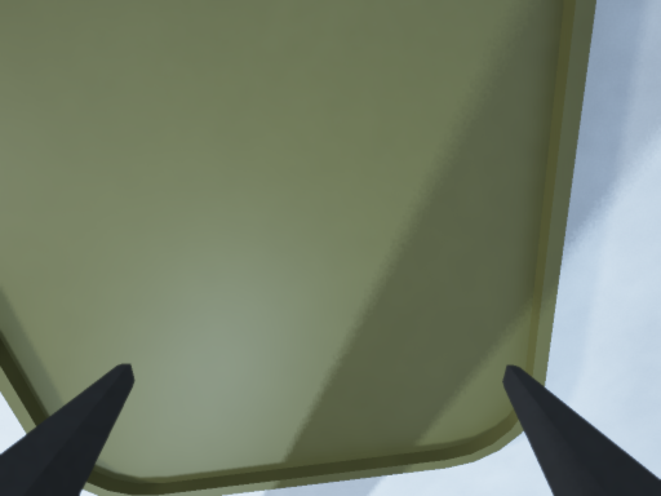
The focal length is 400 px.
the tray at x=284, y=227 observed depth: 17.6 centimetres.
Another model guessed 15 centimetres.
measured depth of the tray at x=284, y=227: 17.6 centimetres.
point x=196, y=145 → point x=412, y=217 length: 9.4 centimetres.
